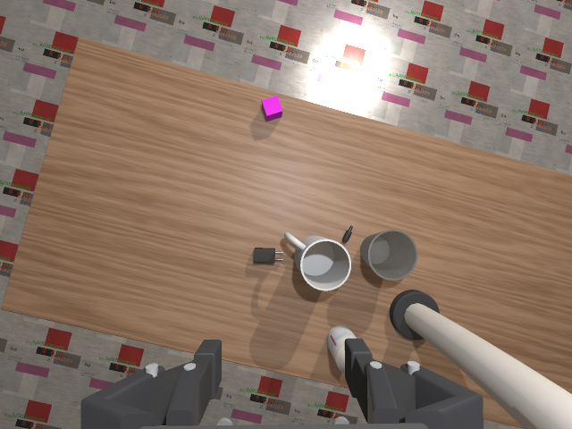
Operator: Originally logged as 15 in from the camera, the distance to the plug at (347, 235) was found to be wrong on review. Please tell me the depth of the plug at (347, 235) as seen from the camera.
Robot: 21.1 in
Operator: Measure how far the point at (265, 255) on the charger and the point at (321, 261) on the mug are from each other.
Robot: 4.2 in
